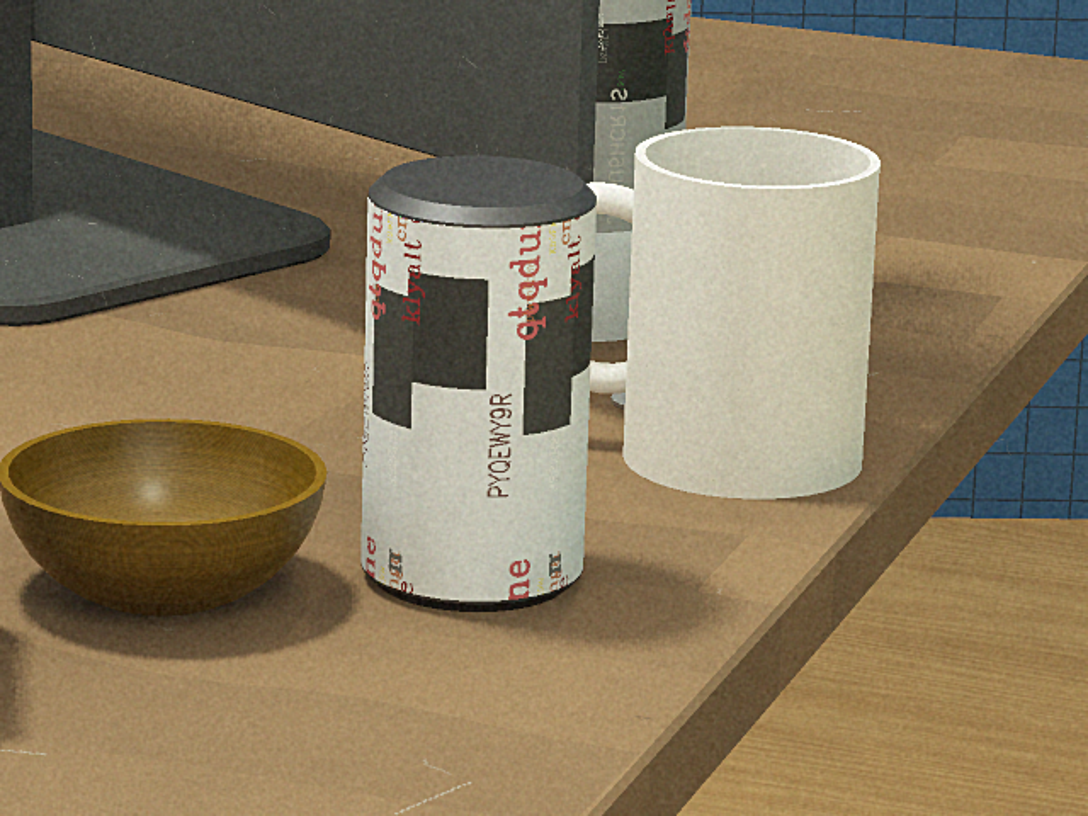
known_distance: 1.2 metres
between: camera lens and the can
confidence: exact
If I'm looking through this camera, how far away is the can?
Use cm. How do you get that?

Depth ≈ 120.0 cm, as given
So the depth is 120.0 cm.
